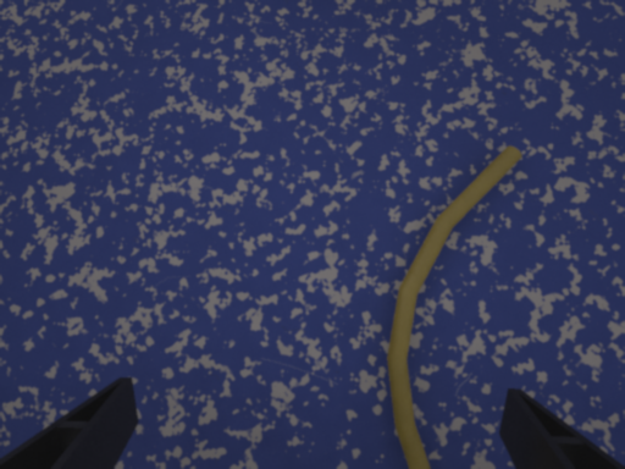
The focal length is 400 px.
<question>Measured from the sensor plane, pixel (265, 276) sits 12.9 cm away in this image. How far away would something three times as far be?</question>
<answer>38.7 cm</answer>
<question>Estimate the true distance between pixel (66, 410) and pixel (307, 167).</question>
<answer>10.9 cm</answer>
